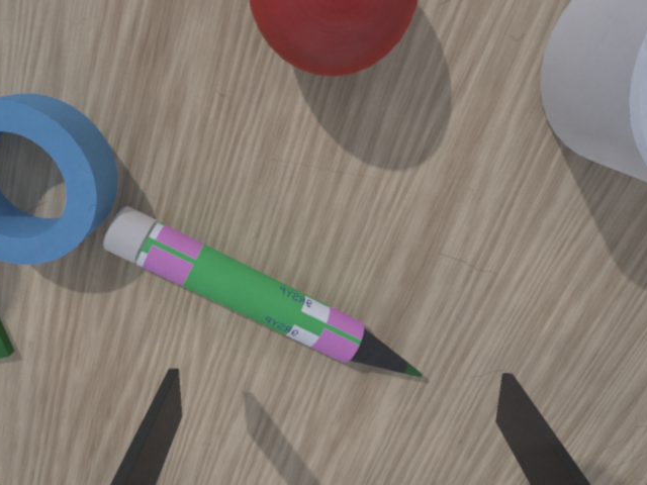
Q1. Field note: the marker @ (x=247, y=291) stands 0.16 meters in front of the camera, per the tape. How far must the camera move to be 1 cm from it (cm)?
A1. 15 cm.

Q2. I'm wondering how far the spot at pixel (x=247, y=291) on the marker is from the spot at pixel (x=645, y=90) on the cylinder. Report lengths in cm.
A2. 11.5 cm.

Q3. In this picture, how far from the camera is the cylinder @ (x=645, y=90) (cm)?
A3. 11.1 cm.

